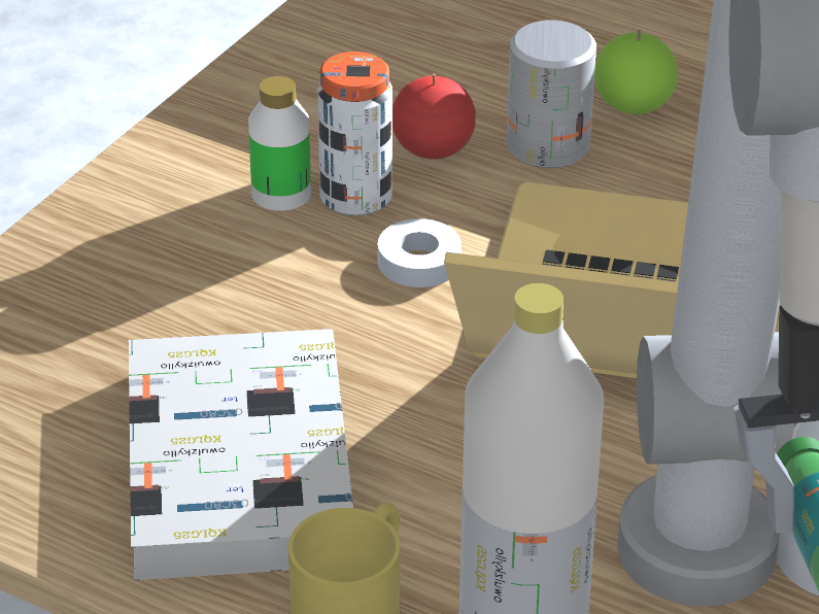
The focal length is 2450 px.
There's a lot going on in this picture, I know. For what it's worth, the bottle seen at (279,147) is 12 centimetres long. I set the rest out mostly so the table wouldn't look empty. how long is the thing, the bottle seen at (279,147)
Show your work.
Actual size ≈ 12.0 cm, as given
So the length is 12.0 cm.
